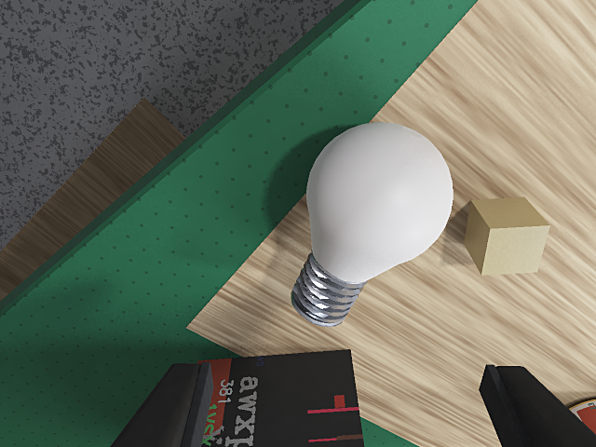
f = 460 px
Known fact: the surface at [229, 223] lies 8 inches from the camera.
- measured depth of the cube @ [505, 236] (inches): 7.1
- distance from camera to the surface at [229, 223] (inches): 8
